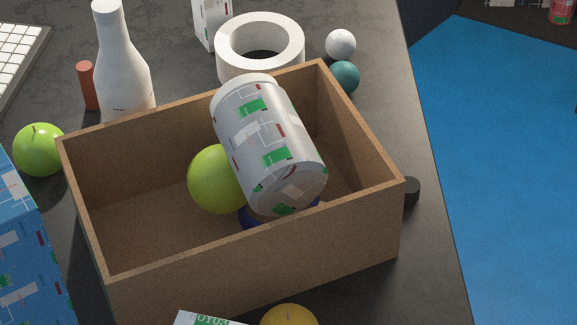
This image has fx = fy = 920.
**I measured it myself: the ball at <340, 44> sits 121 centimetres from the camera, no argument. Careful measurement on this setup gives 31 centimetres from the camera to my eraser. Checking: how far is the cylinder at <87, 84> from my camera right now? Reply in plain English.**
The z-distance from the camera to the cylinder at <87, 84> is 115.4 centimetres.

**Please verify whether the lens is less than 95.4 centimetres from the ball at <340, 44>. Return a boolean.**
false

